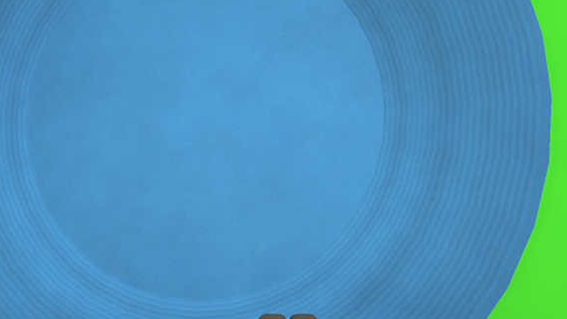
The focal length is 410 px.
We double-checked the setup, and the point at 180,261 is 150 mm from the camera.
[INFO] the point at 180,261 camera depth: 150 mm
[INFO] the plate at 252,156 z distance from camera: 150 mm
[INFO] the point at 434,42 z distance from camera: 140 mm
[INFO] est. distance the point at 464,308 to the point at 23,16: 192 mm
